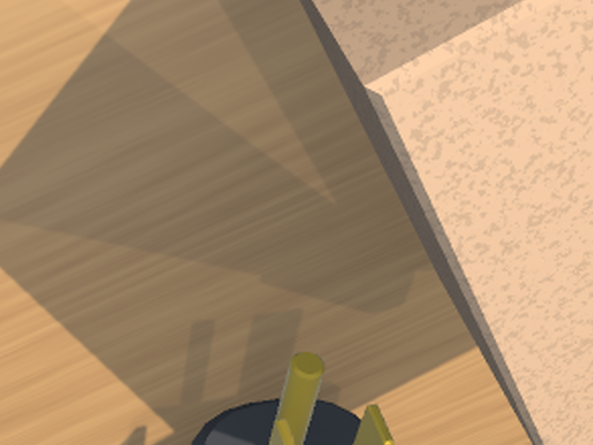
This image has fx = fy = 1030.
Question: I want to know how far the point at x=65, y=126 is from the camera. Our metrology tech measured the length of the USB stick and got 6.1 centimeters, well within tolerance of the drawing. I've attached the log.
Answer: about 11 centimeters

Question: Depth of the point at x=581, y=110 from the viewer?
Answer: about 8 centimeters

